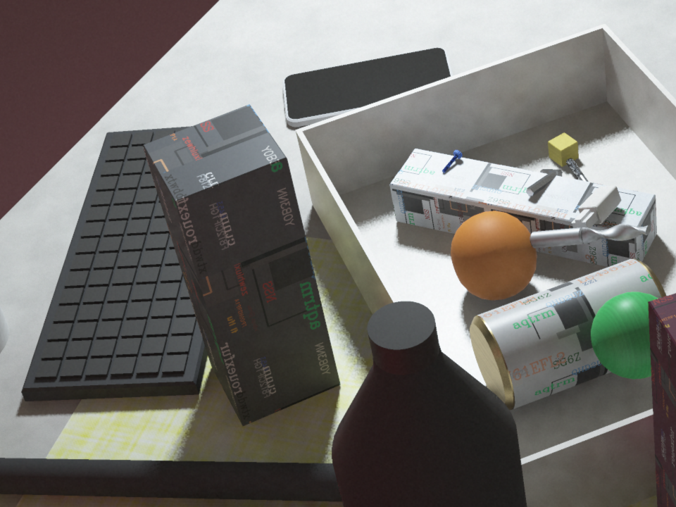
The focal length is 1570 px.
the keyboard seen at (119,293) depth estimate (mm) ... 1182
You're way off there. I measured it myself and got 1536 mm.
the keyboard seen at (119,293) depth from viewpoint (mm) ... 1536
